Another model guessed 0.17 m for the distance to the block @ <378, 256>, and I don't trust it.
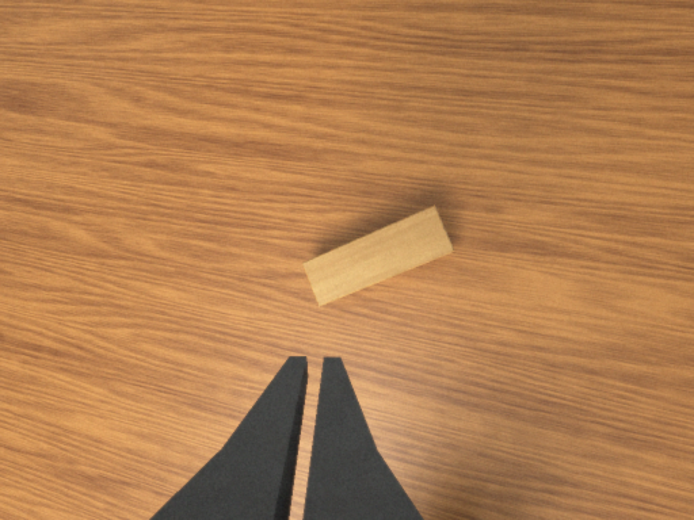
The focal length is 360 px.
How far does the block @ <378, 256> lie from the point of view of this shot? 0.208 m
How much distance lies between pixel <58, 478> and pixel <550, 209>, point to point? 0.394 m
